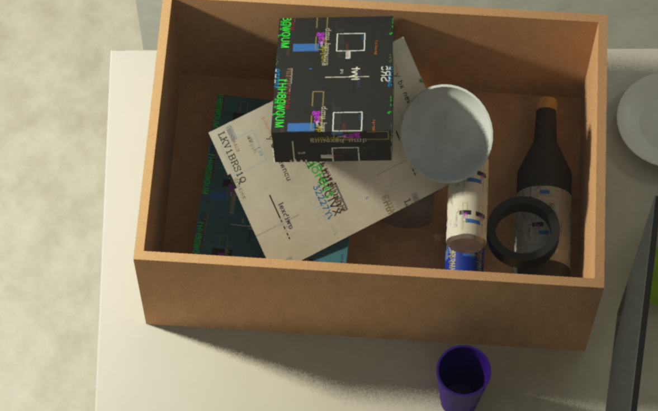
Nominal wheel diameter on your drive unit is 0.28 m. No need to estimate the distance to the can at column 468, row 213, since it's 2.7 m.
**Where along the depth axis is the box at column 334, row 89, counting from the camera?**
2.68 m from the camera.

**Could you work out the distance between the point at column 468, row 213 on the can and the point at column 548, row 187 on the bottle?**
0.15 m

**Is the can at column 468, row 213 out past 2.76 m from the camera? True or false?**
False.

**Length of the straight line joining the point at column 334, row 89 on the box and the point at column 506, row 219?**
It comes to 0.33 m.

